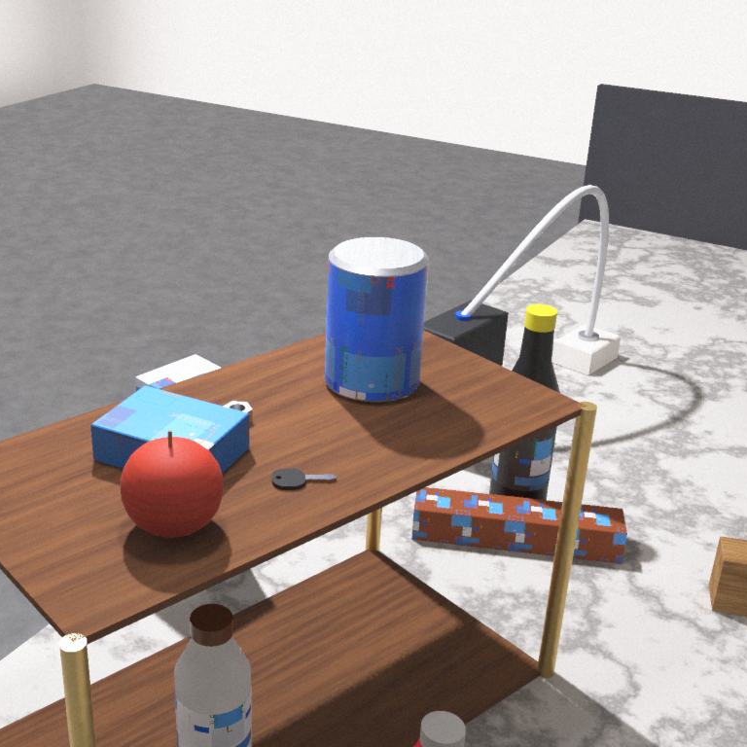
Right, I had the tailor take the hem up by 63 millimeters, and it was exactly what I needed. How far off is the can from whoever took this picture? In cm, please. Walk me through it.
Real size ≈ 12.4 cm
Endpoints: (367, 402), (380, 238)
Size in pixels = √((380 − 367)² + (402 − 238)²) = 165 px
Focal length ≈ 1080 px
Depth = focal length × real size ÷ size in pixels = 1080 × 12.4 ÷ 165 = 81.2 cm
